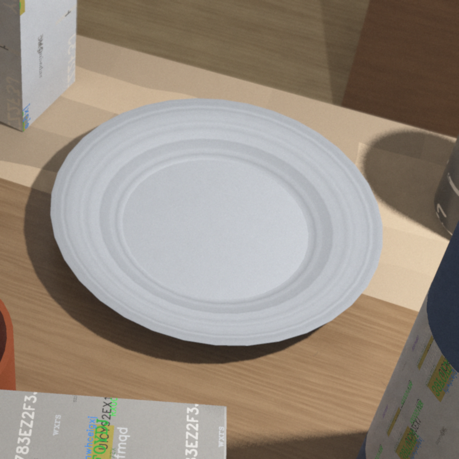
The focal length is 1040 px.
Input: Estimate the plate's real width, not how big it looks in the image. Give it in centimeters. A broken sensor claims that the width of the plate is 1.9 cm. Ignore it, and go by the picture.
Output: 20.5
